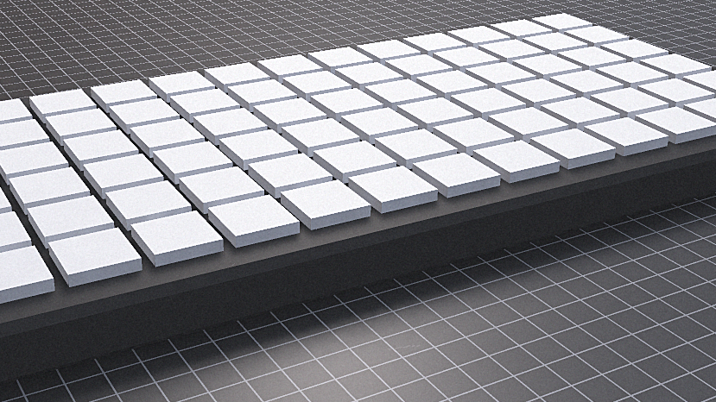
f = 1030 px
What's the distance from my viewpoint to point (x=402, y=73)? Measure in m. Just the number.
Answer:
0.335
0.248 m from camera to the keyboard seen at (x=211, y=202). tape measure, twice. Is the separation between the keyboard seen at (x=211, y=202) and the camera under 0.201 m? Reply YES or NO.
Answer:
NO
